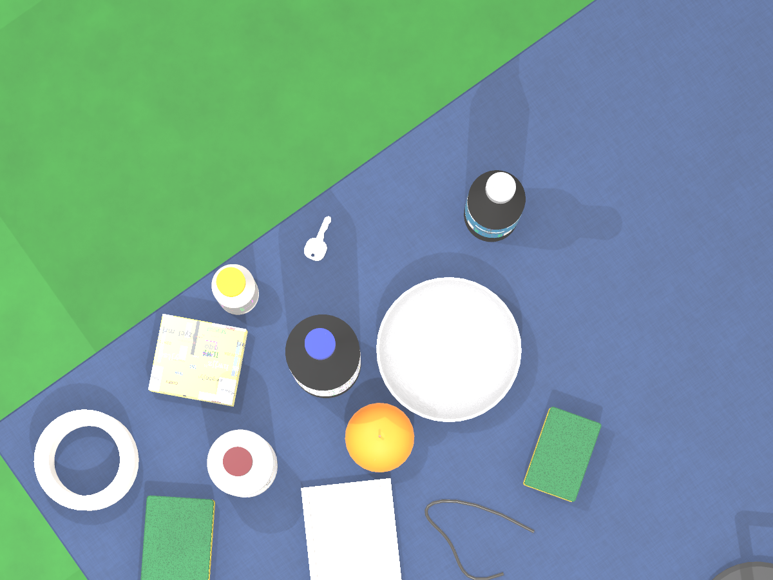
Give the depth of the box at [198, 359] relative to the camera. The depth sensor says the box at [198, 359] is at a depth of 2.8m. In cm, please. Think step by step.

Distance from the camera ≈ 280.0 cm (your figure)
Answer: 280.0 cm
